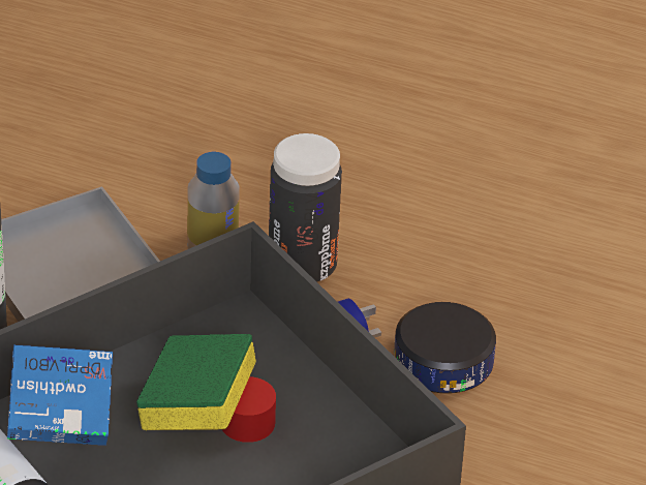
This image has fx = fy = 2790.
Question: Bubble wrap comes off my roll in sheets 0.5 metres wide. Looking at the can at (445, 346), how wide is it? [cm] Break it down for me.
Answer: Depth ≈ 234.8 cm
Edges: (394, 347), (494, 347)
Apparent span = 494 − 394 = 100 px
Actual span = depth × apparent span ÷ focal length = 234.8 × 100 ÷ 2790 = 8.4 cm
